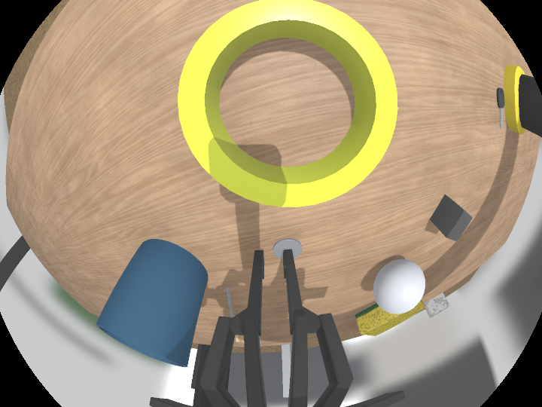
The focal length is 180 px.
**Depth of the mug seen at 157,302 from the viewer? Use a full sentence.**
The distance between the lens and the mug seen at 157,302 is 9.4 centimeters.

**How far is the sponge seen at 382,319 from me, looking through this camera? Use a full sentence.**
The z-distance from the camera to the sponge seen at 382,319 is 18.4 centimeters.

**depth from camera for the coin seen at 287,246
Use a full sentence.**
The camera depth at the coin seen at 287,246 is 13.7 centimeters.

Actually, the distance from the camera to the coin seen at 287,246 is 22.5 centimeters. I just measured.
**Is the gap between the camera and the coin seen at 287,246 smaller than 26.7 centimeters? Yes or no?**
Yes.

